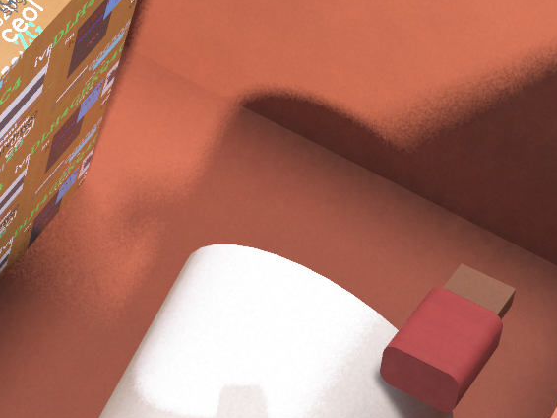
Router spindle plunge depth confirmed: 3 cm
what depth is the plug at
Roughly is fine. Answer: 34 cm
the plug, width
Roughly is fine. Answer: 2 cm
